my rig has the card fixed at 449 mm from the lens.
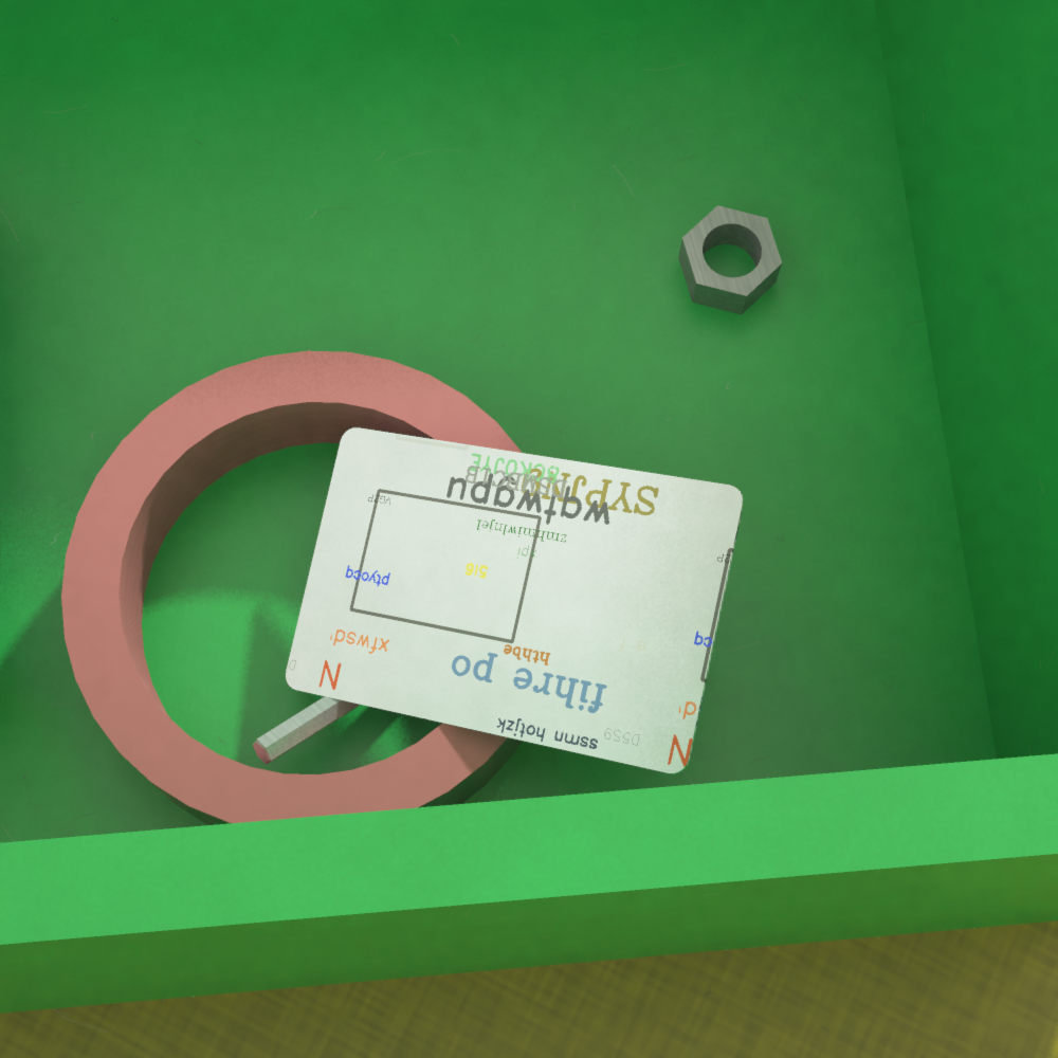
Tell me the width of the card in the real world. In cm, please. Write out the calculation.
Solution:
Distance ≈ 44.9 cm, as given
Endpoints: (484, 731), (545, 457)
Apparent size = √((545 - 484)² + (731 - 457)²) = 281 px
Focal length ≈ 1890 px
Actual size = distance · apparent size / focal length = 44.9 · 281 / 1890 = 6.7 cm
